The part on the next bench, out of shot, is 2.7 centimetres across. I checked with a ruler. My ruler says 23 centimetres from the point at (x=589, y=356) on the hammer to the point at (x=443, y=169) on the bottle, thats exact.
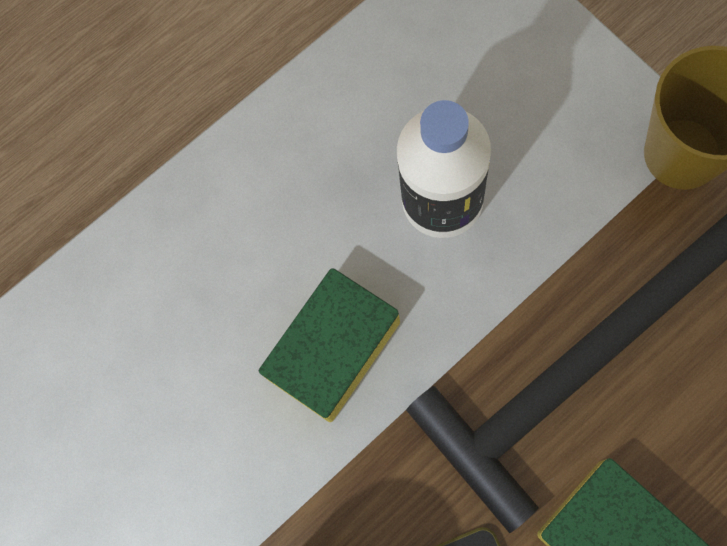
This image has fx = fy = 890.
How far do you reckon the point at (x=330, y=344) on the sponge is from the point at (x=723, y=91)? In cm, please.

45.1 centimetres

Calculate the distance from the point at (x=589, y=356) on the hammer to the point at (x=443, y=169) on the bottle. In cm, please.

23 centimetres

